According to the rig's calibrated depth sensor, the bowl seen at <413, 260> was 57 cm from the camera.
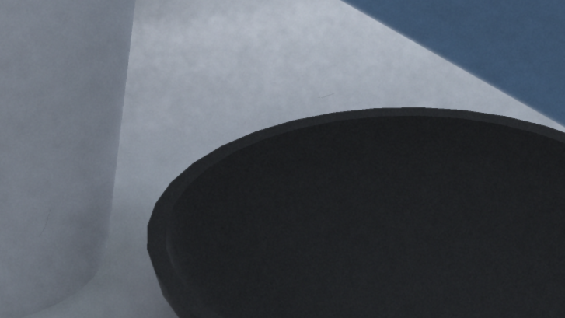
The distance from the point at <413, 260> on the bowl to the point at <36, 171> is 6.6 cm.
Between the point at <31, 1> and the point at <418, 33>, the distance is 167 cm.
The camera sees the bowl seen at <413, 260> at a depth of 57 cm.
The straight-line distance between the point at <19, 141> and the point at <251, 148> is 4.6 cm.
